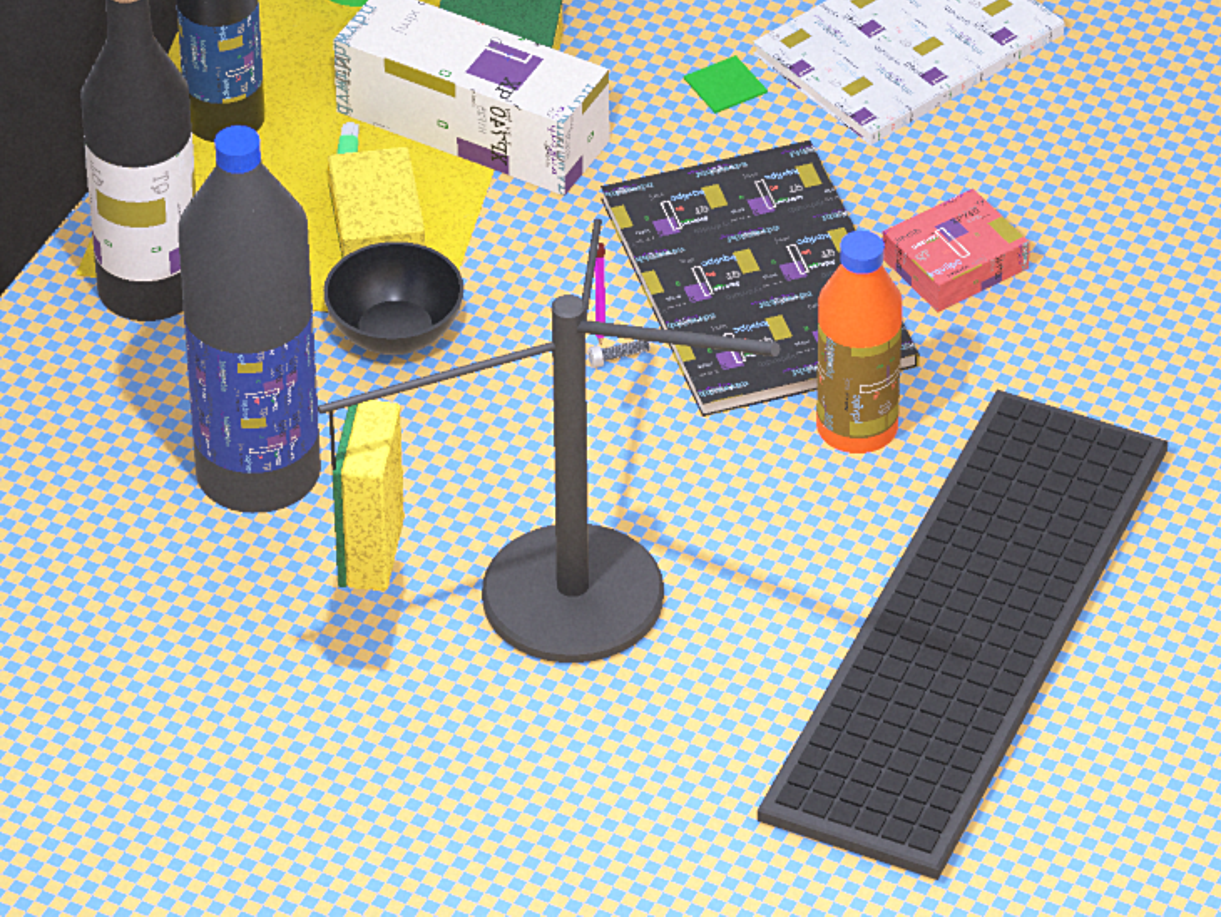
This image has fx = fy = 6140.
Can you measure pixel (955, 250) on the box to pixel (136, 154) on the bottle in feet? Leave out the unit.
2
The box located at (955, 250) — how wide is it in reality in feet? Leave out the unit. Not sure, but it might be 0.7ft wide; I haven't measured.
0.3
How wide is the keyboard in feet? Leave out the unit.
0.4
